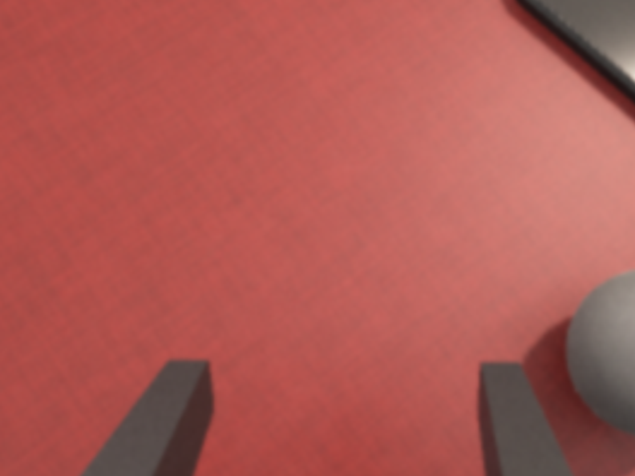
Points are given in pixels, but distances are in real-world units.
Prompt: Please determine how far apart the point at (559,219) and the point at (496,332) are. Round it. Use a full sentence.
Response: Measured in 3D, the distance from the point at (559,219) to the point at (496,332) is 4 cm.

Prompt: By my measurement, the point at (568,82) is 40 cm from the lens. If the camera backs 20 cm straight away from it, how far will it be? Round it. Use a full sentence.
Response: That comes to 60 cm.

